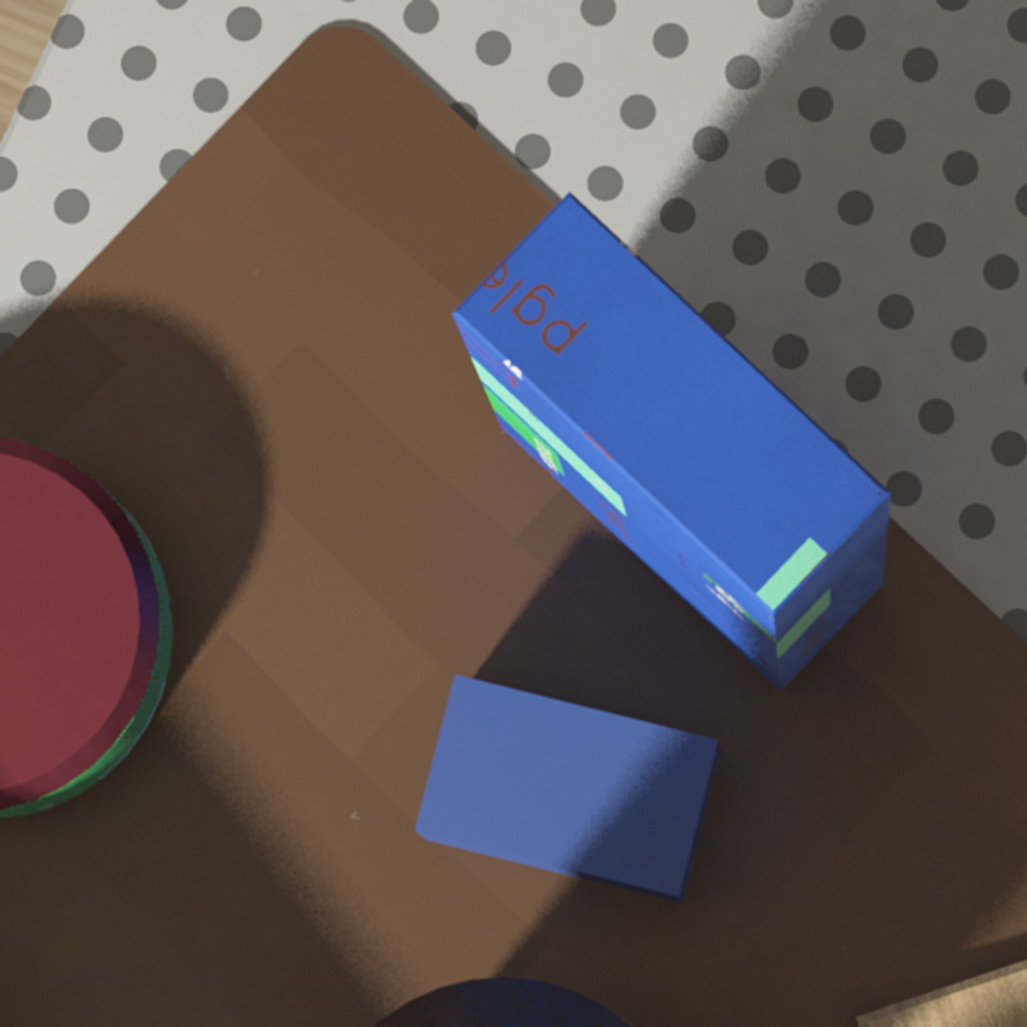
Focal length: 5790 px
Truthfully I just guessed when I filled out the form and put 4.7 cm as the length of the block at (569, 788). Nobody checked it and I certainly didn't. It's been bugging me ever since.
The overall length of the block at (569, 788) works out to 6.2 cm.
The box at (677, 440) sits 115.4 cm from the camera.
